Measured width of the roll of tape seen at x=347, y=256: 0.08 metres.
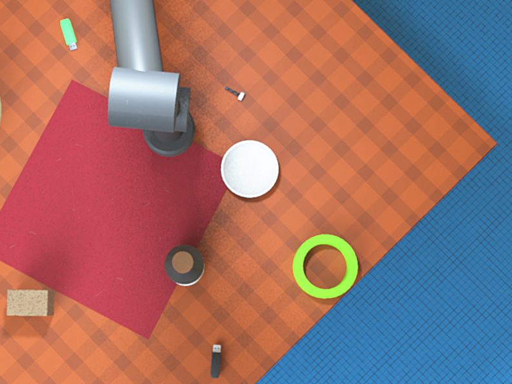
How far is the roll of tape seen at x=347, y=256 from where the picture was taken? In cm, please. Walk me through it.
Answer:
True size = 8.0 cm (from the question)
Opposite edges: (292, 266), (356, 266)
Size in pixels = 356 − 292 = 64 px
Focal length ≈ 930 px
Depth = focal length × true size / size in pixels = 930 × 8.0 / 64 = 116.2 cm
